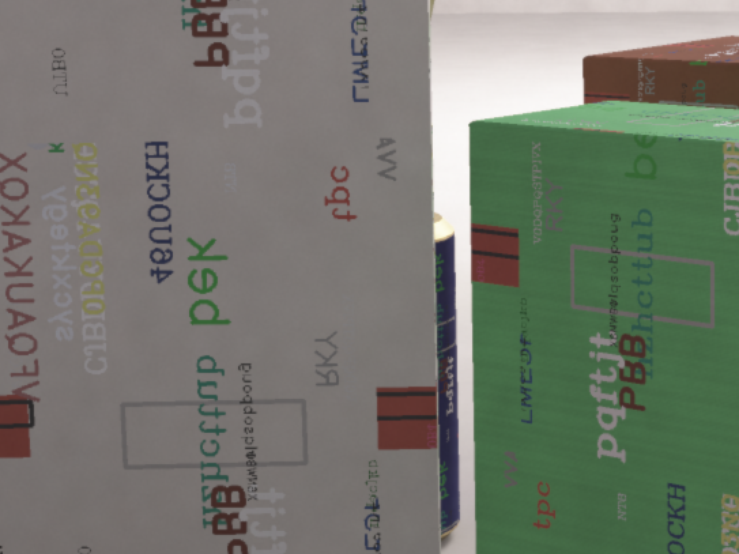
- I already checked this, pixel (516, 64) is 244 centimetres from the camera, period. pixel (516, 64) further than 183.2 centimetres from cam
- yes
